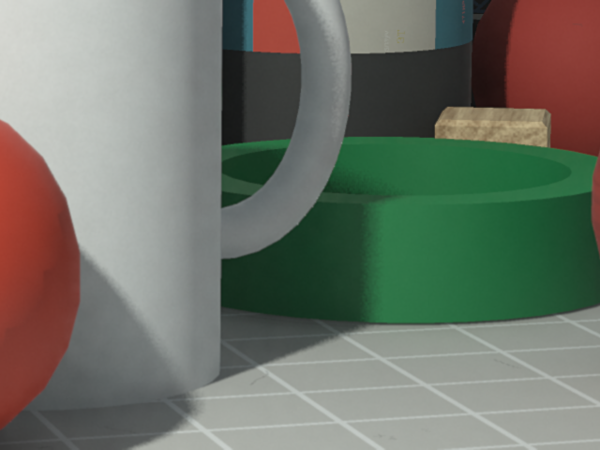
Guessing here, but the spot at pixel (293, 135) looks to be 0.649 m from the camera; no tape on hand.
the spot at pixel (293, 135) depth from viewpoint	0.625 m
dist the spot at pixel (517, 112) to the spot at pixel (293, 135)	0.149 m
